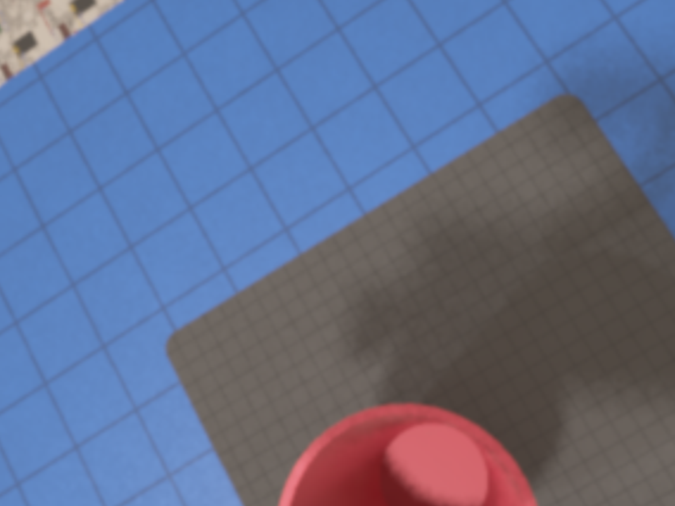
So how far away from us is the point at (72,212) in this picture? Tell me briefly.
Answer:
Estimated at 32.8 cm.
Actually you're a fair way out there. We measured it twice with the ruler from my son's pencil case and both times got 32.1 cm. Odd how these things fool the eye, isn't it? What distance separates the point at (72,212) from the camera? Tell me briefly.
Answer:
The camera is 32.1 cm from the point at (72,212).
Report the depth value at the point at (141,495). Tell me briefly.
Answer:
27.4 cm.
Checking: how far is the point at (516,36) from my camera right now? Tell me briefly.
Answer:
Depth: 27.3 cm.
